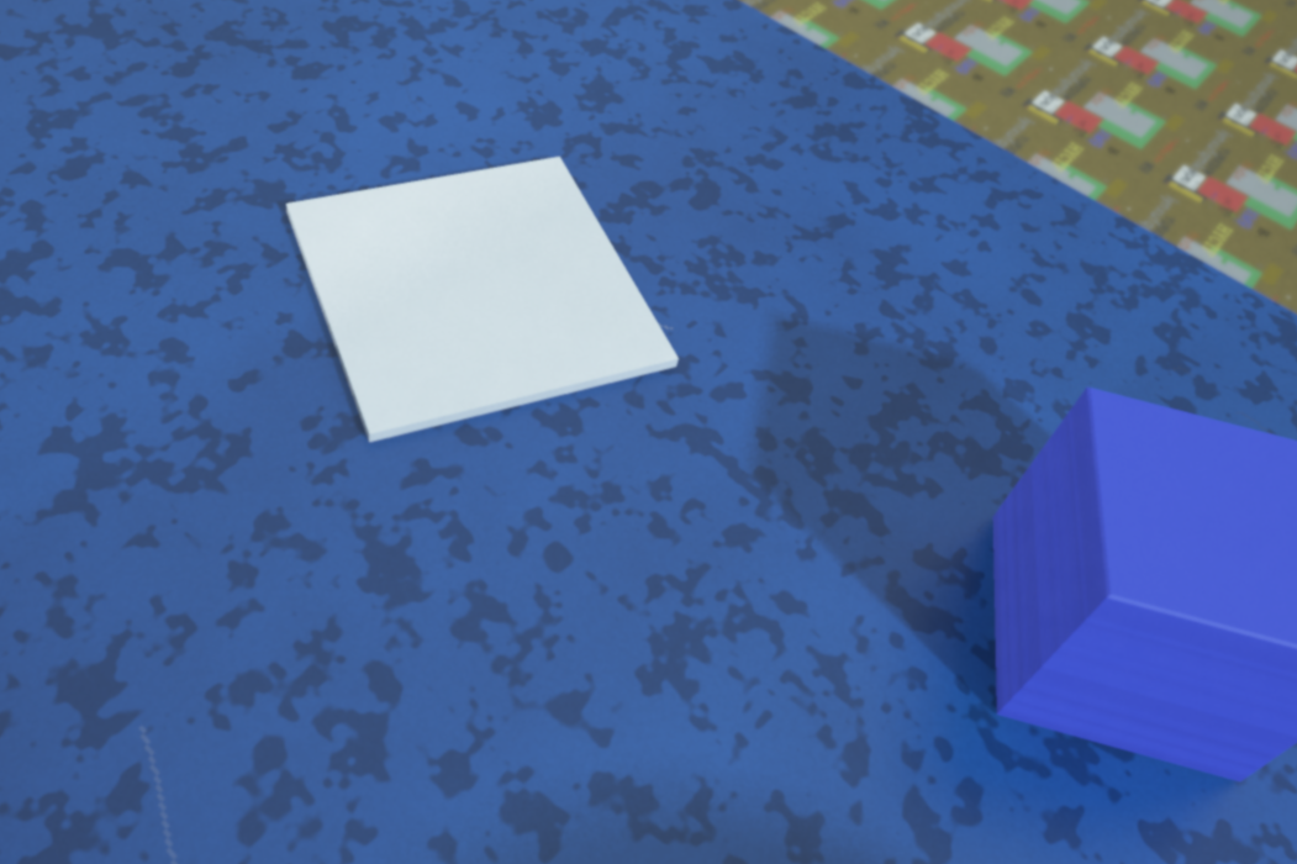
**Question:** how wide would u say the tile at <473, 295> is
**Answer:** 56 millimetres

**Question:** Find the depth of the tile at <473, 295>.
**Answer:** 213 millimetres

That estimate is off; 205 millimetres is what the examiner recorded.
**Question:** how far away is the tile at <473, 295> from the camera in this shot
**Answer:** 205 millimetres

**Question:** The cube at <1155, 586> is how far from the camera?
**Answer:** 143 millimetres

